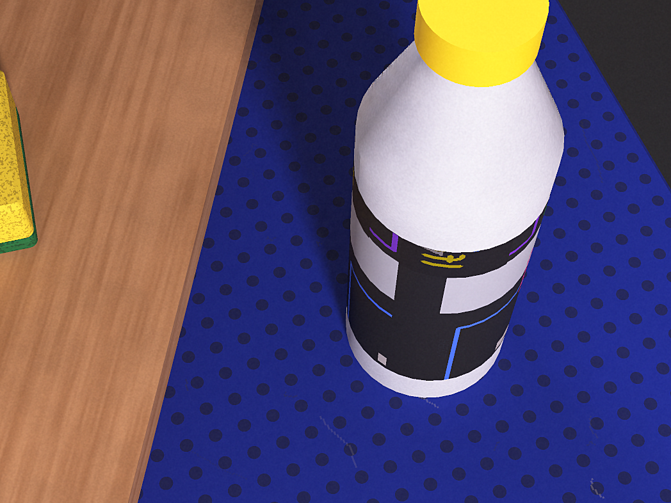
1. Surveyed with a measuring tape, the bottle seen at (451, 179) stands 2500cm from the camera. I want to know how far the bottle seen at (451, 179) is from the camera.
About 30.6cm, going by the photo. Is 2500cm a typo?
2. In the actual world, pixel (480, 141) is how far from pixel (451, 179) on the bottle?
1.3cm
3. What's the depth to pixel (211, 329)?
43cm
